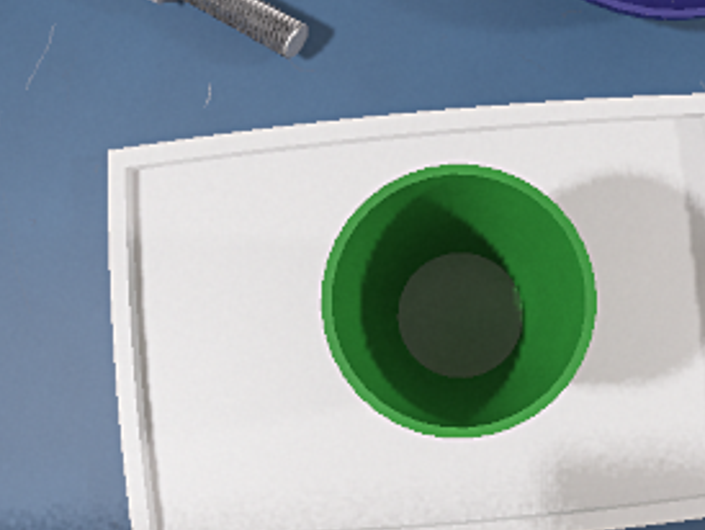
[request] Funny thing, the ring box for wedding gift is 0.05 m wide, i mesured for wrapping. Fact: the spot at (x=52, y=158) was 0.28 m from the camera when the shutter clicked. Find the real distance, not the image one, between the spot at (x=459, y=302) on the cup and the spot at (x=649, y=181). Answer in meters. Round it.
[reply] 0.07 m
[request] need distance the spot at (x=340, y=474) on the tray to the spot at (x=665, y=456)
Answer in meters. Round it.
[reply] 0.1 m
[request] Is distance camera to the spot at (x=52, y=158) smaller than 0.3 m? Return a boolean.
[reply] true
